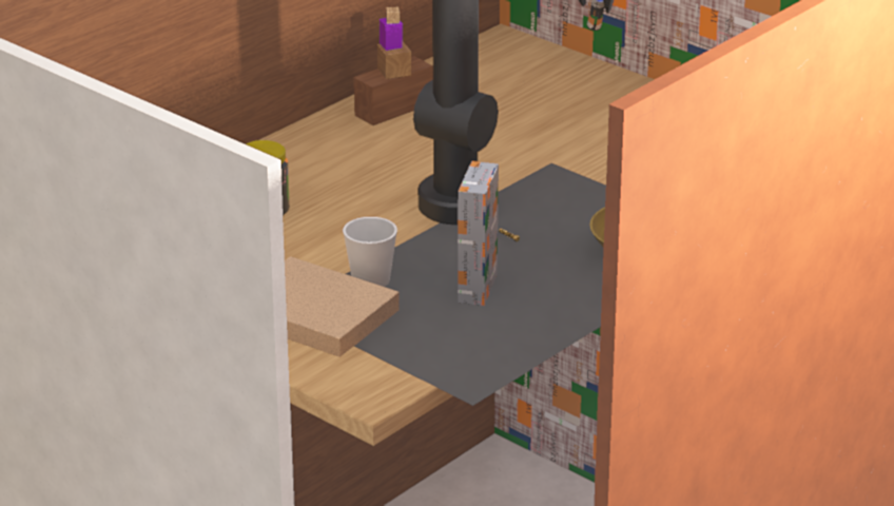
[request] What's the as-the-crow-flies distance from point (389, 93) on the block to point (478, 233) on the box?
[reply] 0.57 m
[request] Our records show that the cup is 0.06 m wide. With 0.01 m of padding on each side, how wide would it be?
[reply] It works out to 0.08 m.
